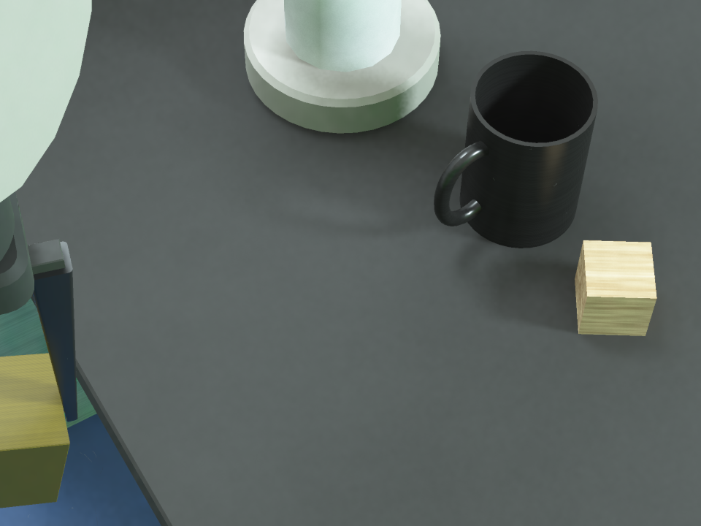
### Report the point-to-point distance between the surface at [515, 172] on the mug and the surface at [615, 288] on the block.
0.094 m

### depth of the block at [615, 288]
0.926 m

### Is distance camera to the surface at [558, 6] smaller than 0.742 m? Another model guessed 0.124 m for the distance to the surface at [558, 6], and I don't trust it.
no

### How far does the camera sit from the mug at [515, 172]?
0.934 m

